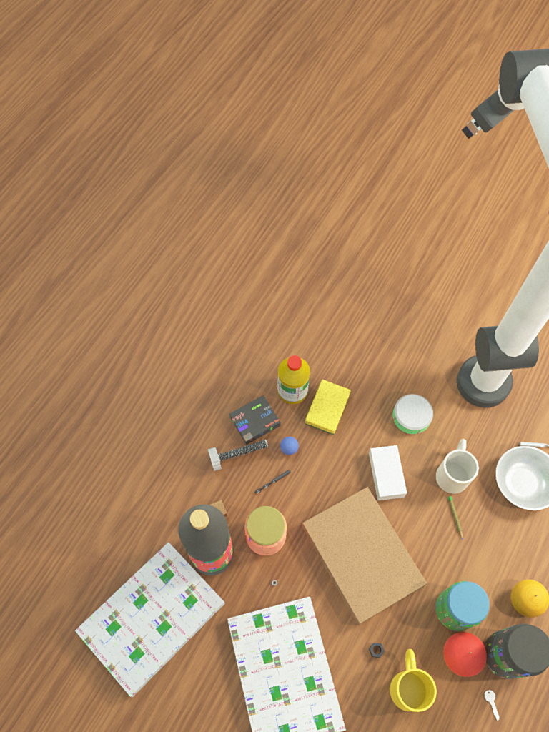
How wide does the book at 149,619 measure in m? 0.17 m
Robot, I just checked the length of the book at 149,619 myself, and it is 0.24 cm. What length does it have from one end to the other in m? I think there's been a mix-up: it looks like 0.24 m, not 0.24 cm.
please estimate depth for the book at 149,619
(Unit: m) 1.45 m
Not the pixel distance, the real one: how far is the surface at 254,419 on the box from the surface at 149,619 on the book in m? 0.46 m
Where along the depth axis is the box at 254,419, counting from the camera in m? 1.63 m
